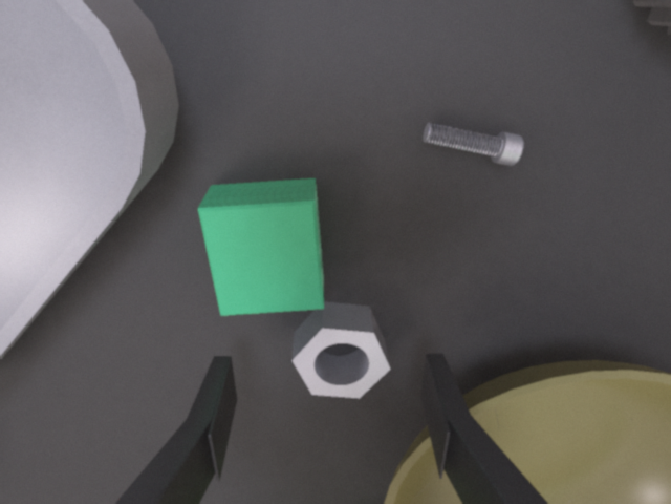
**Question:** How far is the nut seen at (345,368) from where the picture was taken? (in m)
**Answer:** 0.149 m

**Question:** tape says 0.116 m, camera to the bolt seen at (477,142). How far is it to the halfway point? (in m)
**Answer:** 0.058 m

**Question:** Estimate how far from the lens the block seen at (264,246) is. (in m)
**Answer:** 0.115 m

